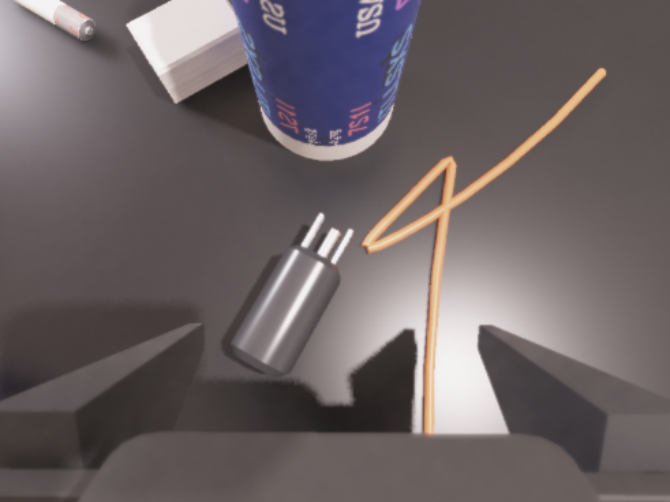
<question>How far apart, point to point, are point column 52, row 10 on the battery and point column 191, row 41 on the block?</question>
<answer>roughly 7.4 cm</answer>
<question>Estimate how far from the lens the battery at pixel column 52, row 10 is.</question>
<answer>roughly 22.3 cm</answer>
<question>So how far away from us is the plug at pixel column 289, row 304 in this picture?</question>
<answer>roughly 17.3 cm</answer>
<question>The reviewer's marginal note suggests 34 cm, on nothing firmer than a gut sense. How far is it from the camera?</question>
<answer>roughly 17.3 cm</answer>
